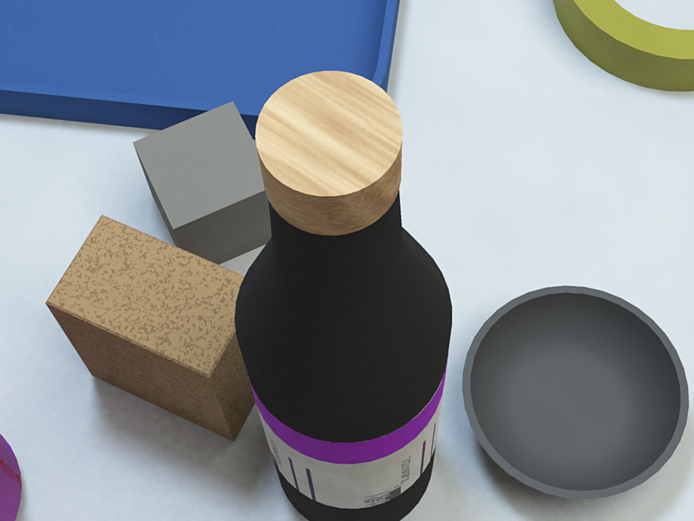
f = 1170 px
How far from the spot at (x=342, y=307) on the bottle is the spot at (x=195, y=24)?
0.289 metres
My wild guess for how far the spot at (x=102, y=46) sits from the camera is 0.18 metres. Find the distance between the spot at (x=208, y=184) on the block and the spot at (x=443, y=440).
0.133 metres
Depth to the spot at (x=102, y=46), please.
0.529 metres
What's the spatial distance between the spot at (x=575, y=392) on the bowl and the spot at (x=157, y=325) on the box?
0.165 metres
